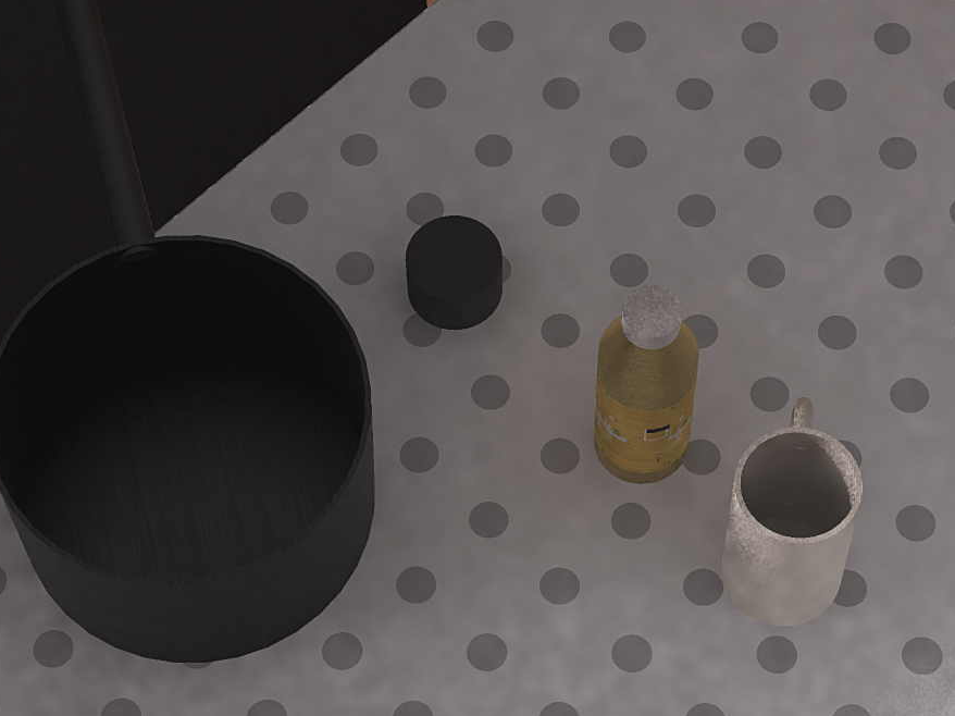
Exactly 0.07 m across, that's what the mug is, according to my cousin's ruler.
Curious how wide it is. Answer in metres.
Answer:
0.07 m wide.
